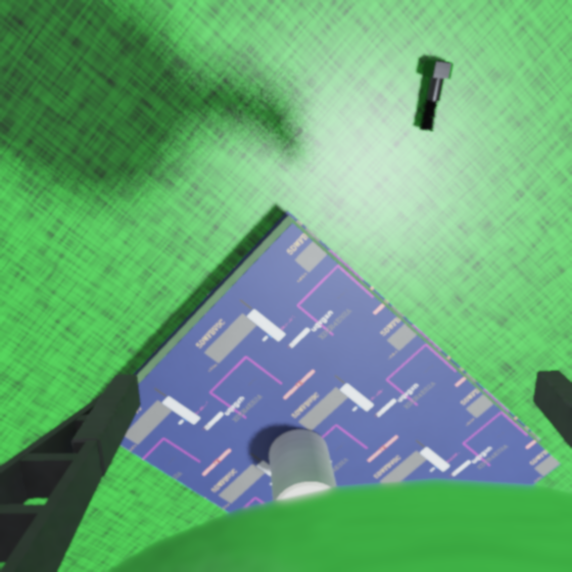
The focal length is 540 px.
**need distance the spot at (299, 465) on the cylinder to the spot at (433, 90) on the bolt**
about 199 millimetres

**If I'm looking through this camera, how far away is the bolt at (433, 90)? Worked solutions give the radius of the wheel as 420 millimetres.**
about 257 millimetres

